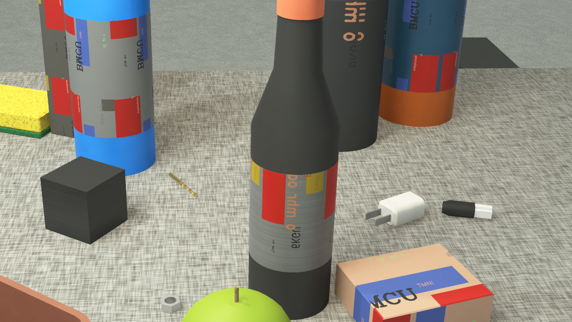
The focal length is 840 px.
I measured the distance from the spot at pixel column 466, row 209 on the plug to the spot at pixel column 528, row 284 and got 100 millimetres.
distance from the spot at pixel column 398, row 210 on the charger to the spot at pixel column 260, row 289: 163 millimetres.
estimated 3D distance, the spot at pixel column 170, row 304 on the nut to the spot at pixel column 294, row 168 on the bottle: 135 millimetres.
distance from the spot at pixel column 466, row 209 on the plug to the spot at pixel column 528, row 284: 100 millimetres.
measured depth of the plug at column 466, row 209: 706 millimetres.
